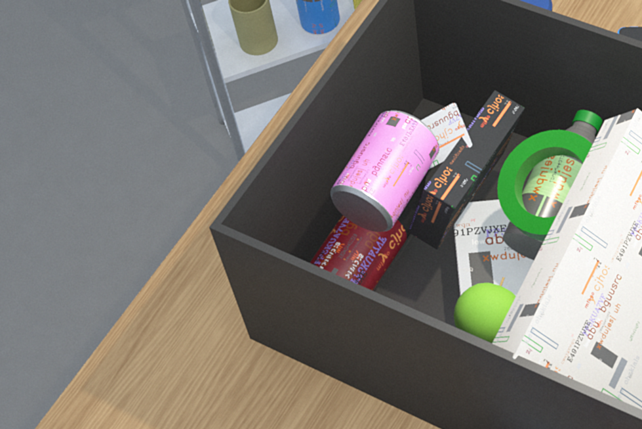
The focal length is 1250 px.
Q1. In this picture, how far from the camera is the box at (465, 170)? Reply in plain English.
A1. The camera is 1.32m from the box at (465, 170).

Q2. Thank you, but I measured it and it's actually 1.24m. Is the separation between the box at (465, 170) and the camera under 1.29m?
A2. Yes.

